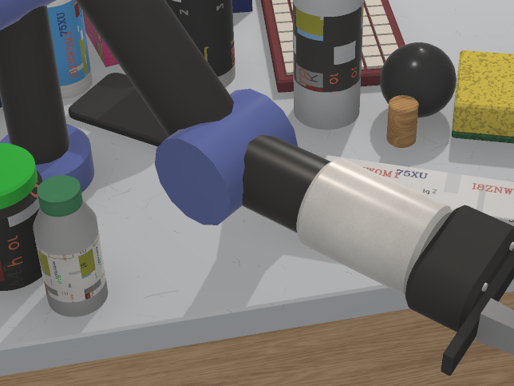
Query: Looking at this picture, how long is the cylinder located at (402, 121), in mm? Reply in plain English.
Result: I make the cylinder located at (402, 121) about 45 mm.
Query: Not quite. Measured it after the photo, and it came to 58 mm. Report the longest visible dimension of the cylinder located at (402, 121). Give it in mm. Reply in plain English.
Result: 58 mm.
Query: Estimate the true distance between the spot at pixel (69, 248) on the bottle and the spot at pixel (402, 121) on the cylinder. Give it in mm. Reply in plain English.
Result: Straight line: 417 mm.
